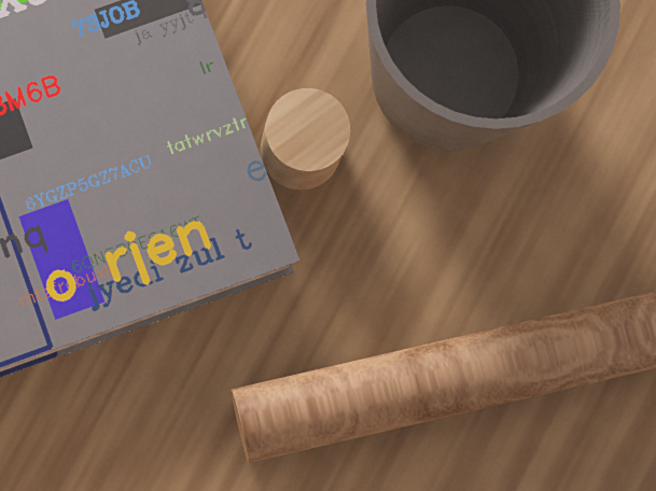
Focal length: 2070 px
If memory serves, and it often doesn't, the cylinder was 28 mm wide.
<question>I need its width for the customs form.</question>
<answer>I'd say 27 mm.</answer>
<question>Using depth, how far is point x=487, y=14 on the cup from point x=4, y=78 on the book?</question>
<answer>171 mm or so.</answer>
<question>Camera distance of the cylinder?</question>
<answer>Its depth is about 681 mm.</answer>
